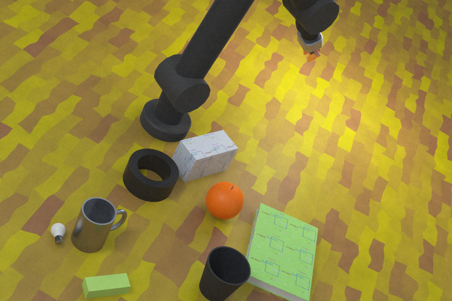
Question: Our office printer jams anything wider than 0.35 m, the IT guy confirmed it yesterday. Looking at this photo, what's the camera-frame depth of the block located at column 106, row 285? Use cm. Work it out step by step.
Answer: Real span ≈ 8.6 cm
Edge pixels: (82, 288), (129, 282)
Span in pixels = √((129 − 82)² + (288 − 282)²) = 47 px
Focal length ≈ 670 px
Distance from the camera = focal length × real span ÷ span in pixels = 670 × 8.6 ÷ 47 = 122.6 cm
